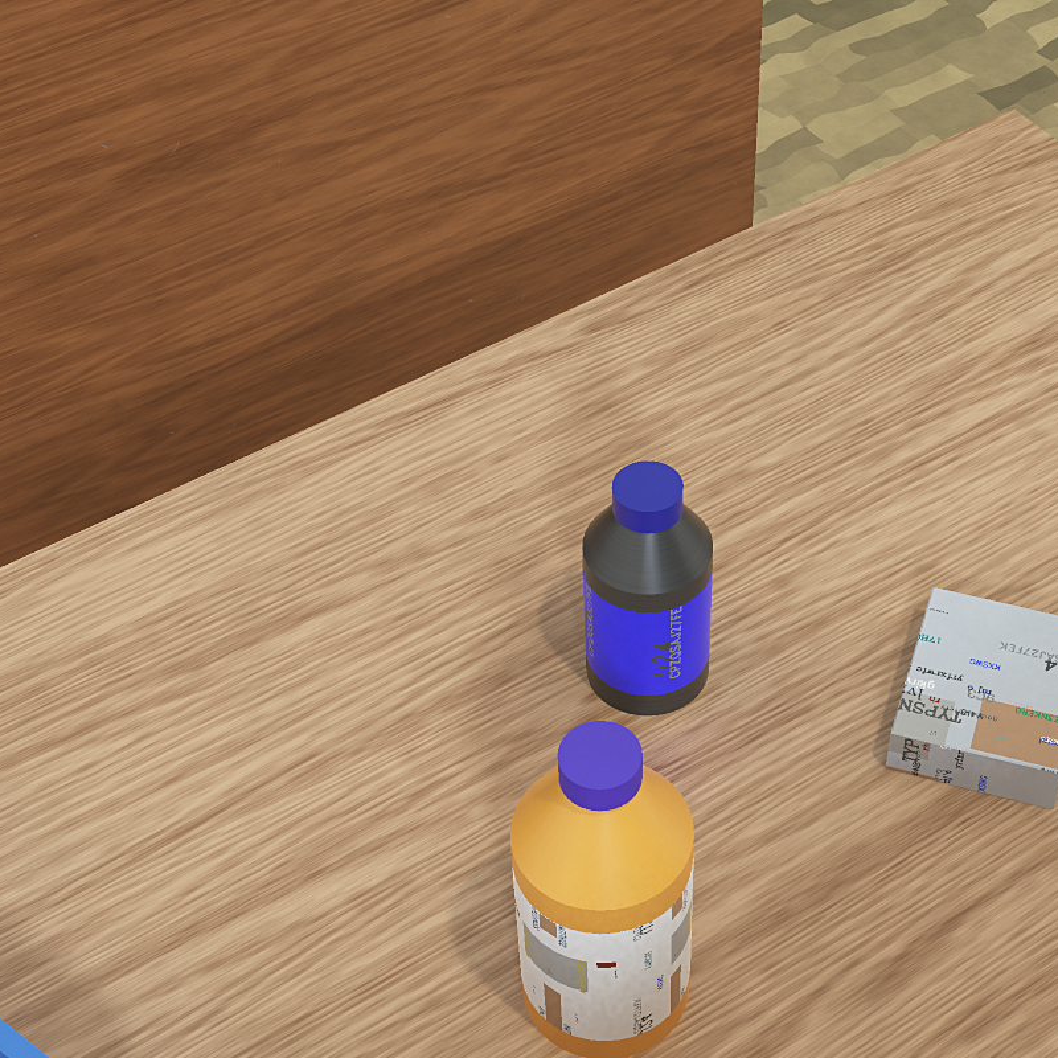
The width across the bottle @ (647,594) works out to 5.5 cm.
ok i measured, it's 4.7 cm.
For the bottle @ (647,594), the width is 4.7 cm.
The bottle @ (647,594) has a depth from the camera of 75.6 cm.
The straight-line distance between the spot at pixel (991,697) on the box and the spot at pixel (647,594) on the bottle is 13.9 cm.
